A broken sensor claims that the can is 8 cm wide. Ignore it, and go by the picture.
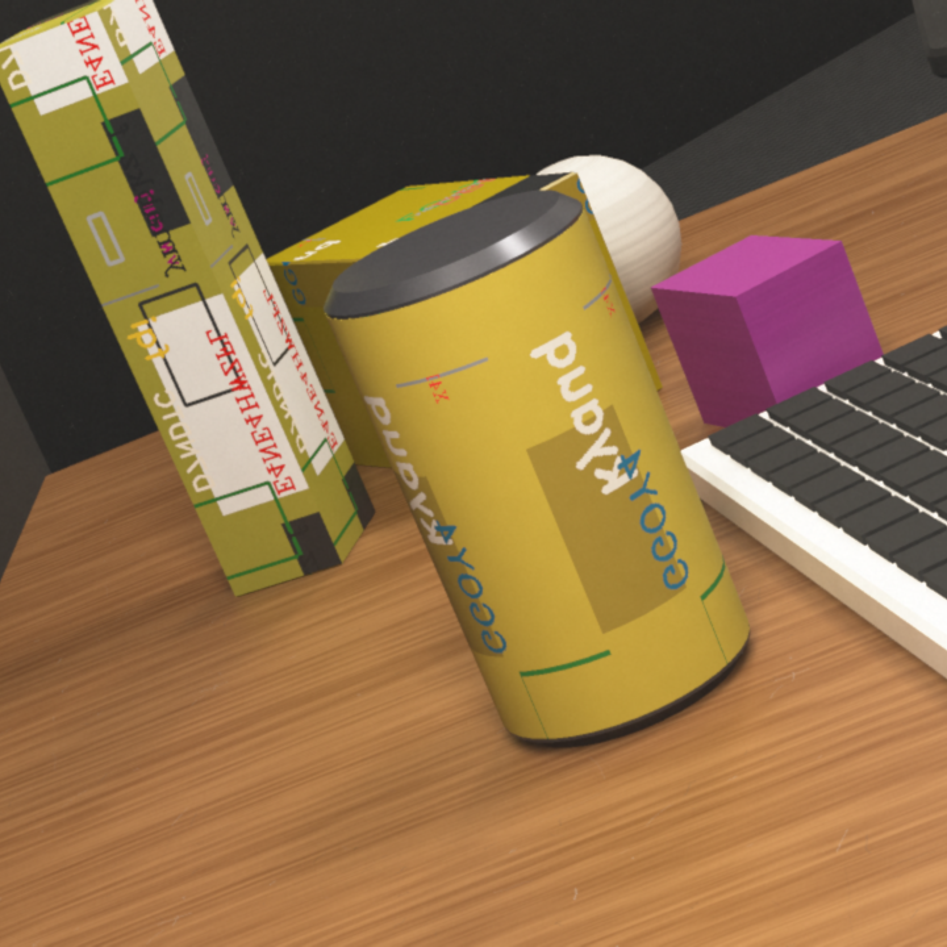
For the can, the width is 6.5 cm.
